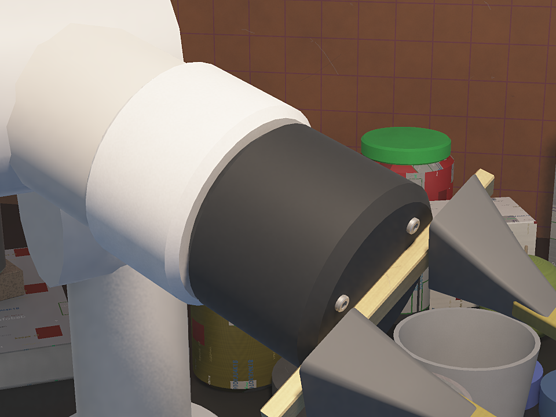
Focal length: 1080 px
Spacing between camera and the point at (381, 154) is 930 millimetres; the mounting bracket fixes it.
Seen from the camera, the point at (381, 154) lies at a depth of 930 millimetres.
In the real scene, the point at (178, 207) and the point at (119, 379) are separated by 286 millimetres, point to point.
